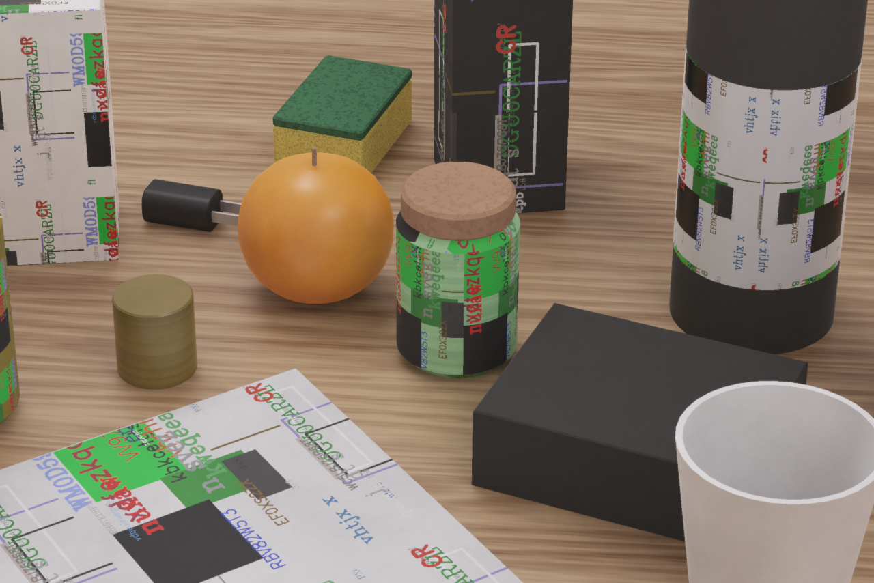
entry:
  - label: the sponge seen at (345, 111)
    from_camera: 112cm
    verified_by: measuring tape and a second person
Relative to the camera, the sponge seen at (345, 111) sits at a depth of 112cm.
